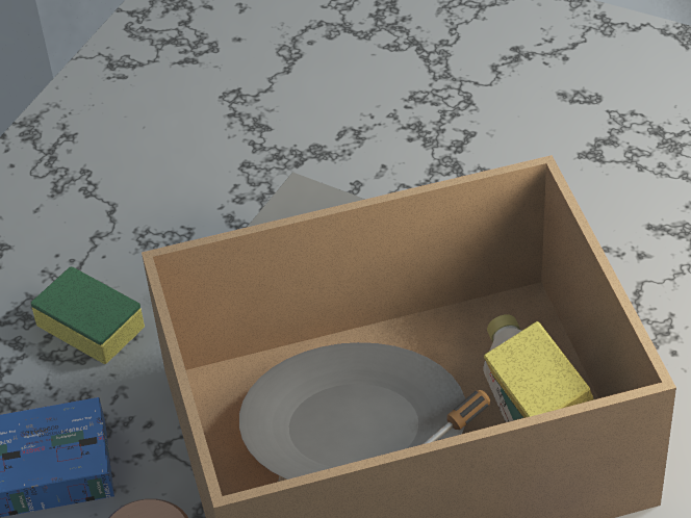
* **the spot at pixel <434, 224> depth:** 1.7 m
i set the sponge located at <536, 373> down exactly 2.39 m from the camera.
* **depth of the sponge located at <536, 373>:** 2.39 m
